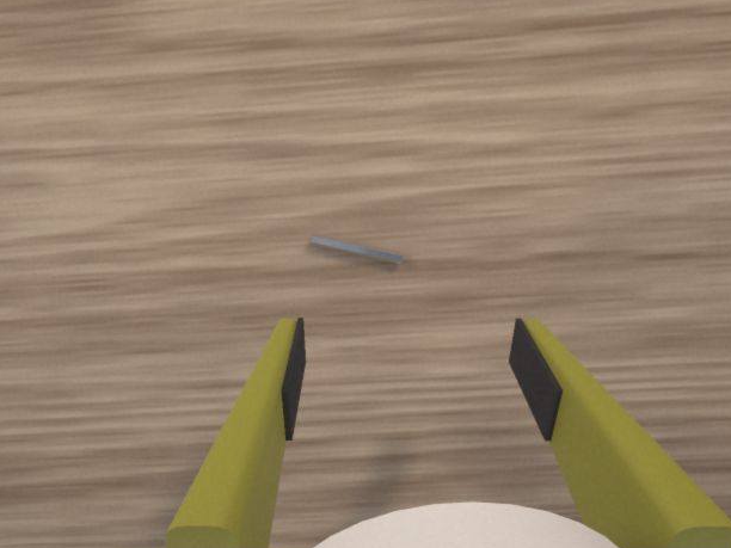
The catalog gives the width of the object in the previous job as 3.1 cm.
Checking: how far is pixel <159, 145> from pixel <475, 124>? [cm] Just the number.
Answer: 13
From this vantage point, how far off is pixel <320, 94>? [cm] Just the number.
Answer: 19.2
